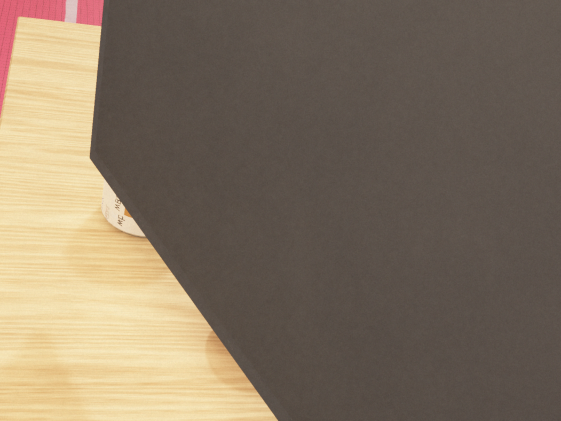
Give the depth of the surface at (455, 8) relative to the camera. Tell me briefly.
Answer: 24 centimeters.
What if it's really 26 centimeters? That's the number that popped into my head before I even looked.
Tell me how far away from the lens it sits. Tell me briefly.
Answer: 24 centimeters or so.
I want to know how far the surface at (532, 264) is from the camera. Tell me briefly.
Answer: Maybe 23 centimeters.
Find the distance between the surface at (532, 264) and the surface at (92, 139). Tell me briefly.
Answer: Looks like 35.1 centimeters.
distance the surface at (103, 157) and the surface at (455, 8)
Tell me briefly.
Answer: About 31.1 centimeters.
